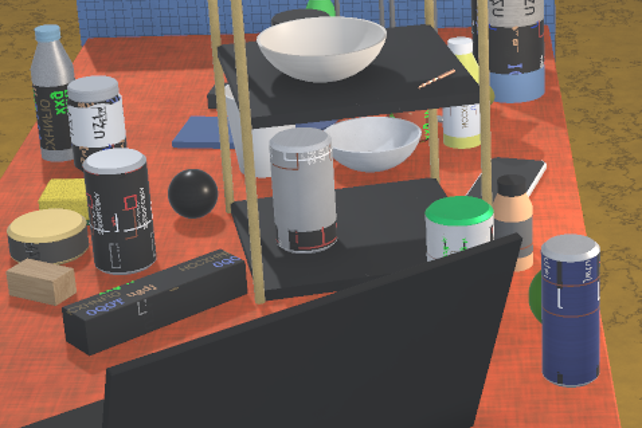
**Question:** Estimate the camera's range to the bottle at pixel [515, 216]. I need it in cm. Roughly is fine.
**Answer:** roughly 178 centimeters

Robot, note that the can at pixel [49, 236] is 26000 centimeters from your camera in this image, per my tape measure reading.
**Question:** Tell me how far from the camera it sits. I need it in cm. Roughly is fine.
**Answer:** That 26000 centimeters doesn't fit this picture. I'd estimate 187 centimeters.

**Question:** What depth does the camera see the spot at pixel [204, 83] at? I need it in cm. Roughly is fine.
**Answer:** roughly 241 centimeters

